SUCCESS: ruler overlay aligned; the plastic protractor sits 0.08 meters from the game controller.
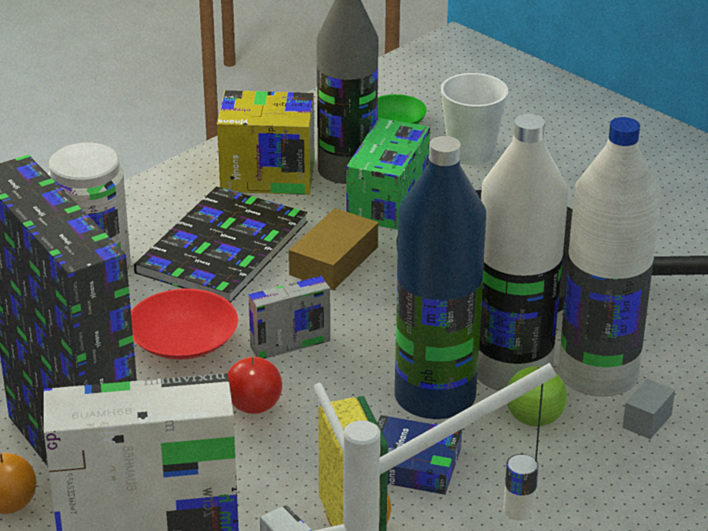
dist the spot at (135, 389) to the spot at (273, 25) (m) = 2.81
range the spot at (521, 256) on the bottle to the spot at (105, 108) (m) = 2.31
